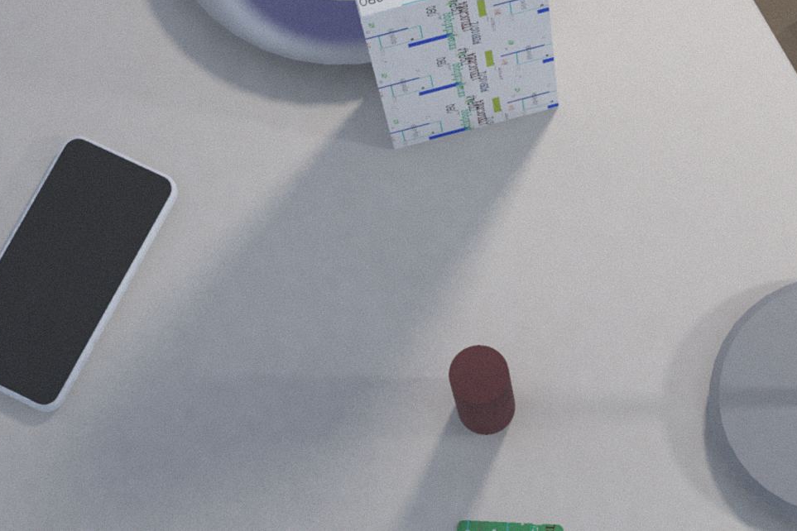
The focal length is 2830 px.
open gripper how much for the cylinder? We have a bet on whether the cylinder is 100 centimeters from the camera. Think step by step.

Depth ≈ 139.2 cm
Edge pixels: (454, 395), (510, 384)
Size in the image = √((510 - 454)² + (395 - 384)²) = 57 px
Physical size = depth × size in the image / focal length = 139.2 × 57 / 2830 = 2.8 cm
